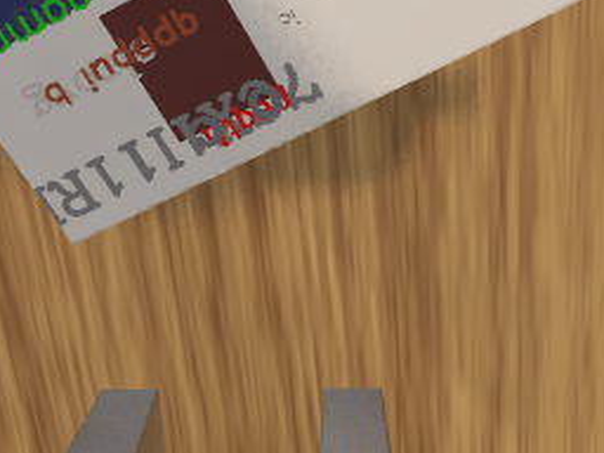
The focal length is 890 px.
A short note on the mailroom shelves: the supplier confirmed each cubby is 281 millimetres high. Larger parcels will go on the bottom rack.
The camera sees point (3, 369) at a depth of 314 millimetres.
